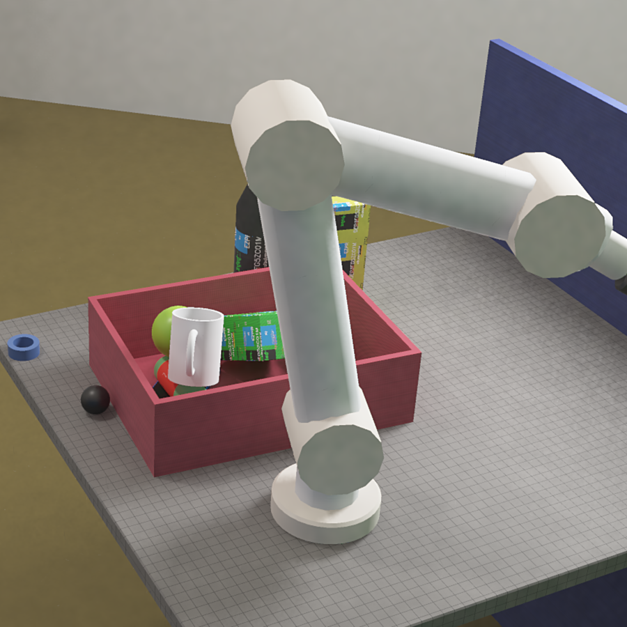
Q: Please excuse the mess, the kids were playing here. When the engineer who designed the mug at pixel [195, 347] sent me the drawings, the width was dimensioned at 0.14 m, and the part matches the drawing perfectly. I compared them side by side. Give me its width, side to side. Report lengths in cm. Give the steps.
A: Real span: about 14.0 cm, as given
No estimate is needed, so the answer is 14.0 cm.
